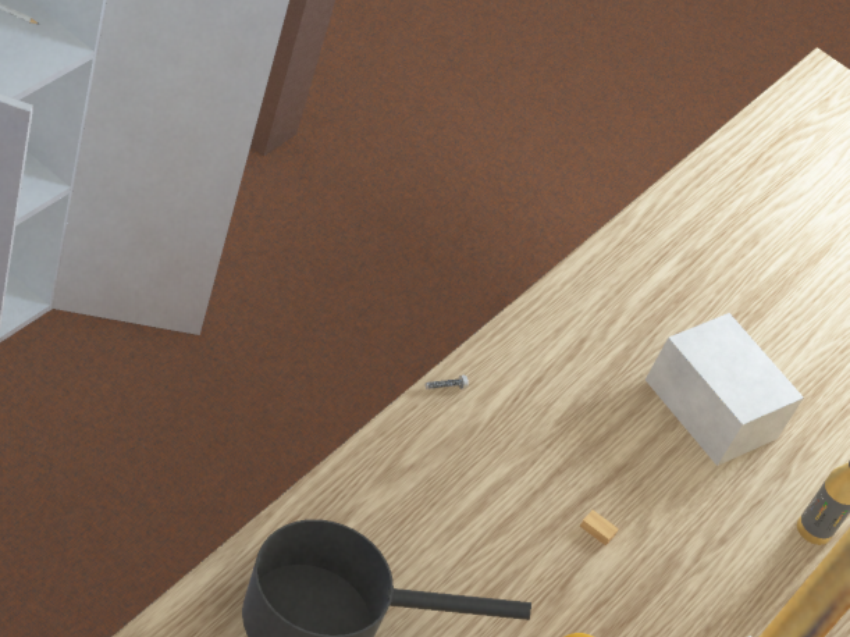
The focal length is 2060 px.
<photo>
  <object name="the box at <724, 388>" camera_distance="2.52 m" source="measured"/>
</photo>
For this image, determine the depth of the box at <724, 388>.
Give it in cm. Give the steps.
Distance from the camera = 252.0 cm (given)
So the depth is 252.0 cm.
